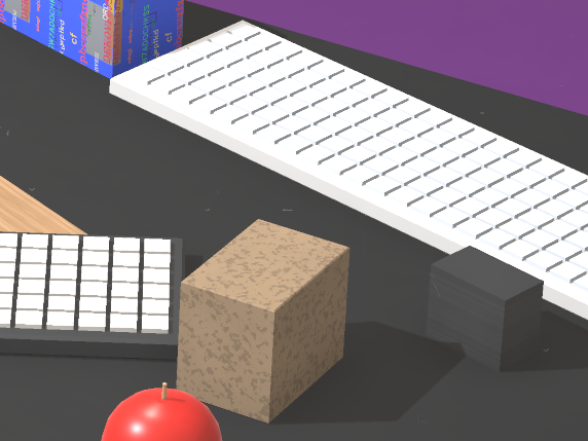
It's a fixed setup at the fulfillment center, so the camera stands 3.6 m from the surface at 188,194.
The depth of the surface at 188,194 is 3.6 m.
